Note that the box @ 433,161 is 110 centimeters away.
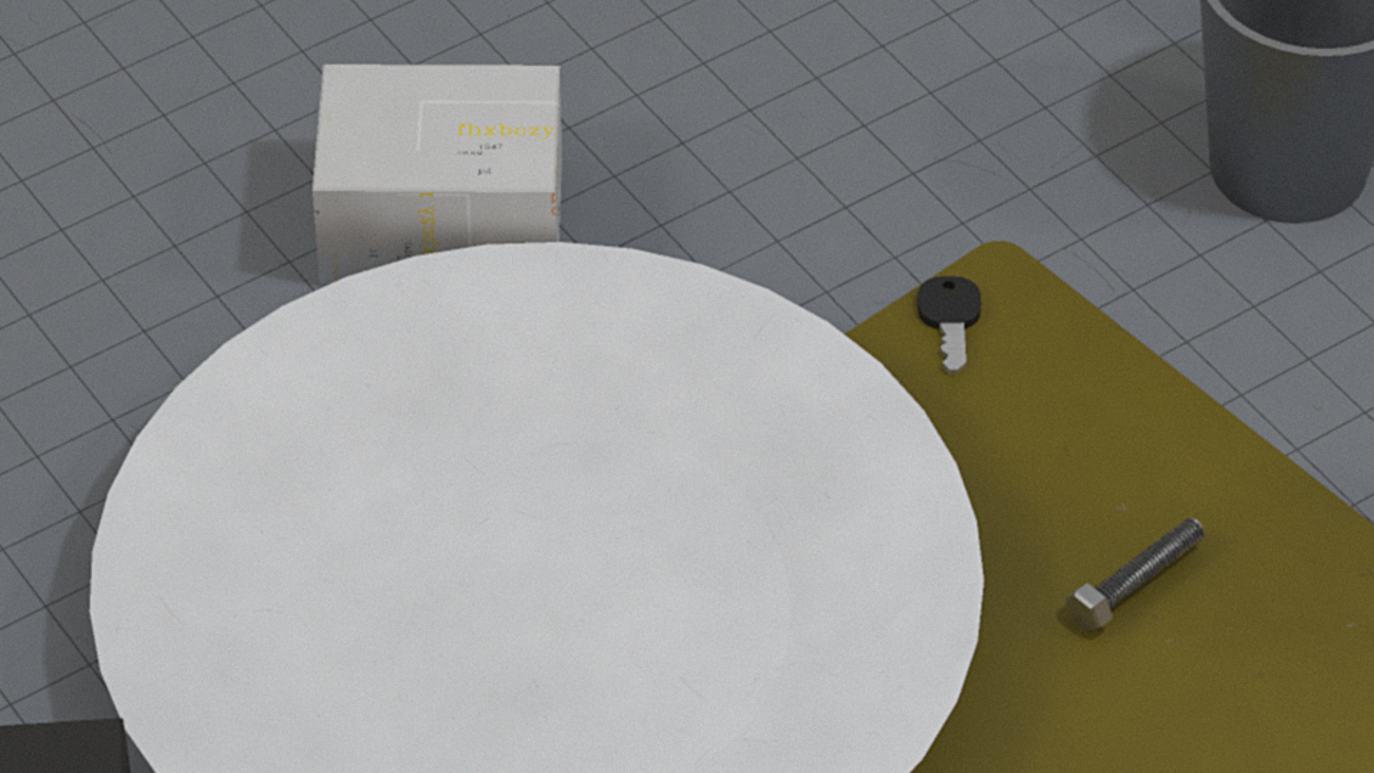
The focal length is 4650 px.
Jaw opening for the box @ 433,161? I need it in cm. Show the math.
Depth = 110.0 cm (your figure)
Edges: (314, 174), (560, 174)
Span in pixels = 560 - 314 = 246 px
Physical span = depth * span in pixels / focal length = 110.0 * 246 / 4650 = 5.8 cm
